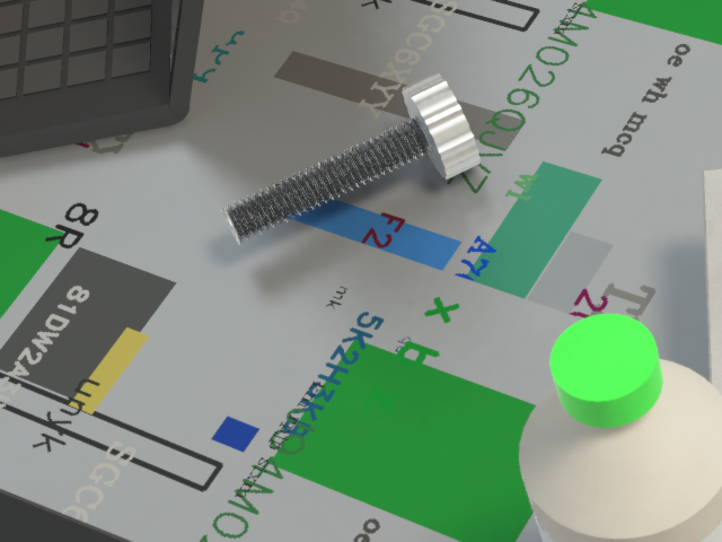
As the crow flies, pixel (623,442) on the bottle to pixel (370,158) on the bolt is 253 mm.
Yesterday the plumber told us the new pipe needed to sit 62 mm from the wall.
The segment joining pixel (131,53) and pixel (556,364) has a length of 364 mm.
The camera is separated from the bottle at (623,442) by 671 mm.
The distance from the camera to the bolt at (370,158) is 897 mm.
